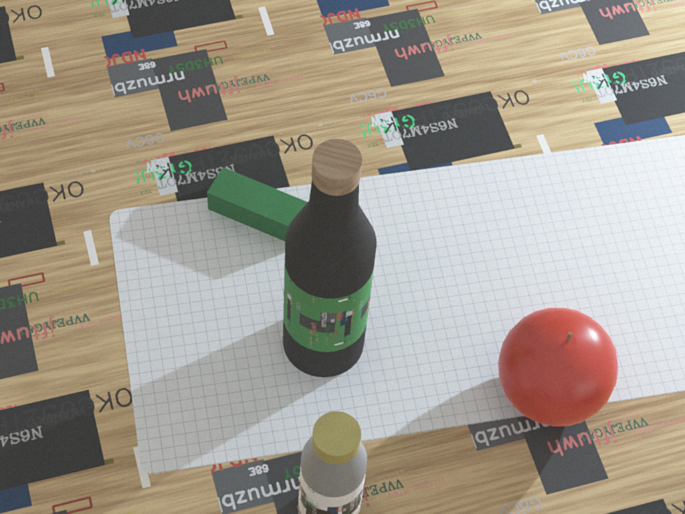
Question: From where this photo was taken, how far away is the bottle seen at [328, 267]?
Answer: 92.1 centimeters

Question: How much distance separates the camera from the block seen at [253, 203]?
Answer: 109.4 centimeters

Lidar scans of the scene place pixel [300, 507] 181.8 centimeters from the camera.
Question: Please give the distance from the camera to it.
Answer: 181.8 centimeters

